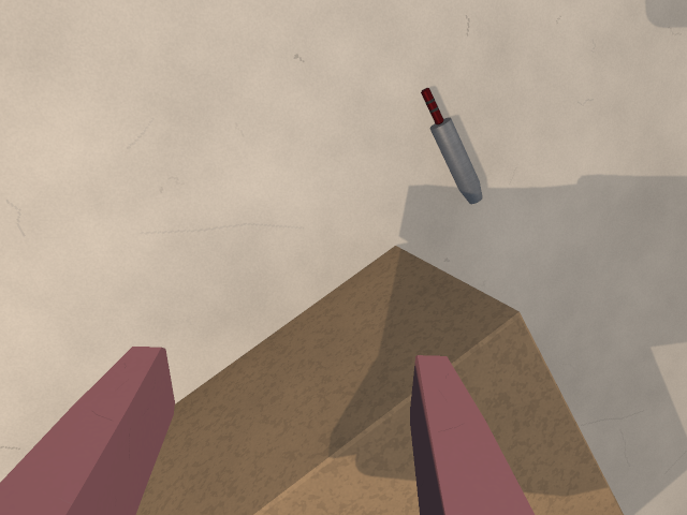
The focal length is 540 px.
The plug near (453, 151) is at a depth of 20 centimetres.
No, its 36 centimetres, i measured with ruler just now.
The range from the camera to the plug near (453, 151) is 36 centimetres.
